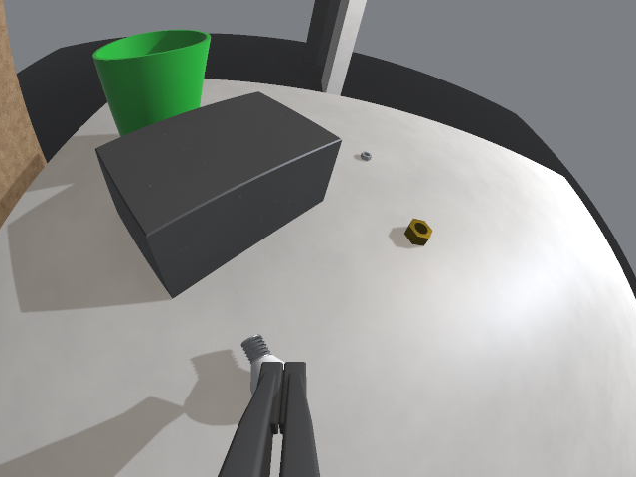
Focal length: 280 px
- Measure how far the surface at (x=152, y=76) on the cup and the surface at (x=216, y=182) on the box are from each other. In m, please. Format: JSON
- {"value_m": 0.094}
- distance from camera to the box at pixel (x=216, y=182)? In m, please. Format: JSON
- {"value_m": 0.131}
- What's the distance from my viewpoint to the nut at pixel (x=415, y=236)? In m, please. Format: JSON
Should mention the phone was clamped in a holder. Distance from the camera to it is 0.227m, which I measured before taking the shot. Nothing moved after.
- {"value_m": 0.227}
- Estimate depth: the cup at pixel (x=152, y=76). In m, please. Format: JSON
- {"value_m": 0.148}
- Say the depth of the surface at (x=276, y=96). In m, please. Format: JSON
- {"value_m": 0.361}
